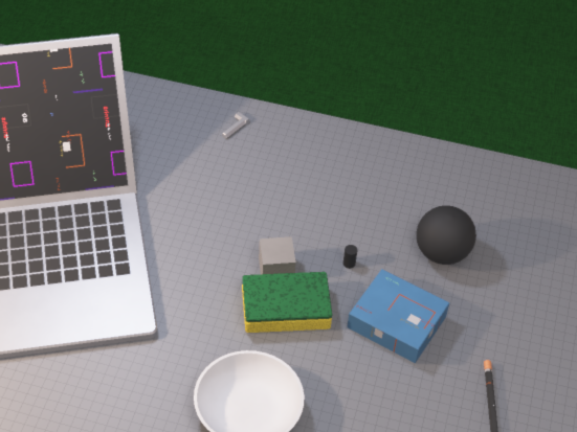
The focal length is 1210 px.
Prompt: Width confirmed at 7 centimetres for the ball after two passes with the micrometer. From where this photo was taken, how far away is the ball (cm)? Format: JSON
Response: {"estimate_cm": 142}

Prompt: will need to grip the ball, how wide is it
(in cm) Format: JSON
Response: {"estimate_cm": 7}

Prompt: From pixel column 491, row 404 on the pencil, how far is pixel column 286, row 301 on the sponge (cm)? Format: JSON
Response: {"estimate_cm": 26}

